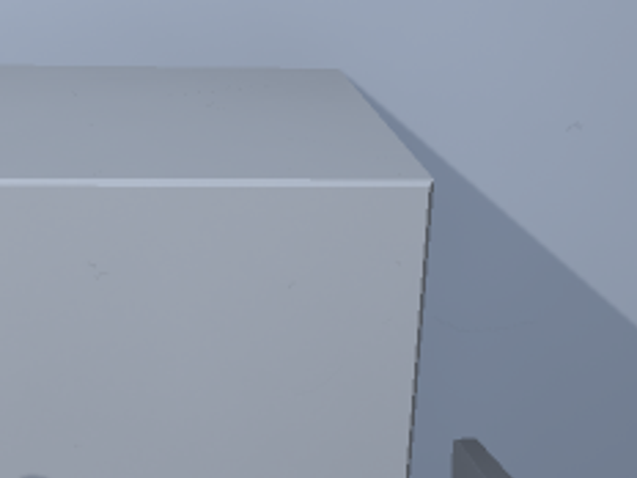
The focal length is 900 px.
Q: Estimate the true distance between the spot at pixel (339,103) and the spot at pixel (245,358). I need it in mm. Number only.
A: 60
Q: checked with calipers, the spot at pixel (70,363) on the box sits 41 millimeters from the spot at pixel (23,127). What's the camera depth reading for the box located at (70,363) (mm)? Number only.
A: 128
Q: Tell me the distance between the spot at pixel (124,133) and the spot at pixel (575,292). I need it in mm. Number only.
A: 136
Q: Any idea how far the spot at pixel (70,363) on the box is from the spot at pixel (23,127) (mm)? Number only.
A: 41
